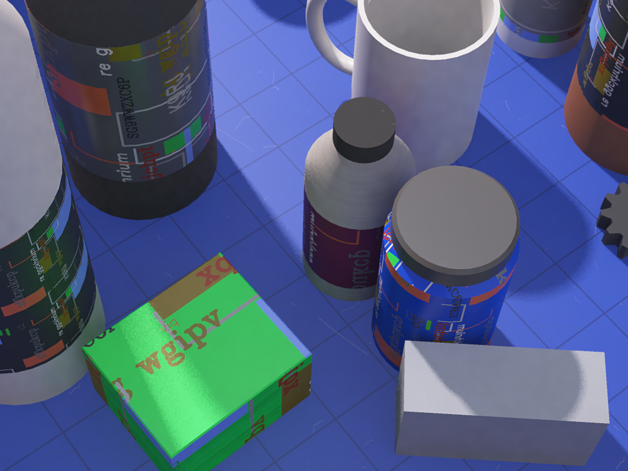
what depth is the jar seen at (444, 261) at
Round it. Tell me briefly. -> The jar seen at (444, 261) is at a depth of 57 cm.
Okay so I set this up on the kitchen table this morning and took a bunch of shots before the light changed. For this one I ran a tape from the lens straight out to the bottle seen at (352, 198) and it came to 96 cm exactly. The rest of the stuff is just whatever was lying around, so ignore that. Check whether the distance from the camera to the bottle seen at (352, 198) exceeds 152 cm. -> no
